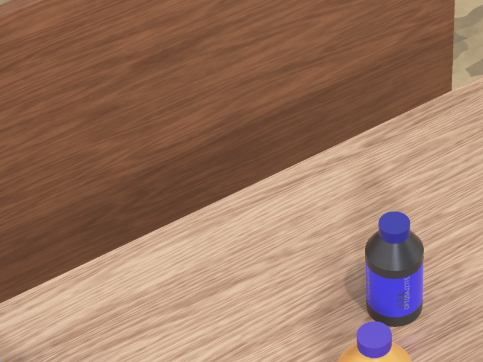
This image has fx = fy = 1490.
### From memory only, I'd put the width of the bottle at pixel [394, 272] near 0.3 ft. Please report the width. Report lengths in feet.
About 0.2 ft across.

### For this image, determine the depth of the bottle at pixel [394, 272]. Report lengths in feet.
I'd say 4.7 ft.

